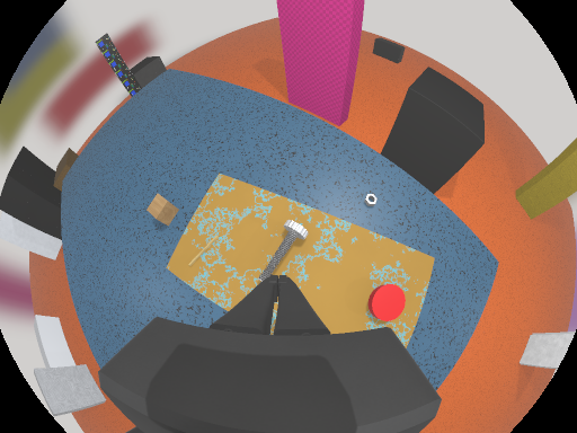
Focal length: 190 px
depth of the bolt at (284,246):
27.9 centimeters.
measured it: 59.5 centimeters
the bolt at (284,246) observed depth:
59.5 centimeters.
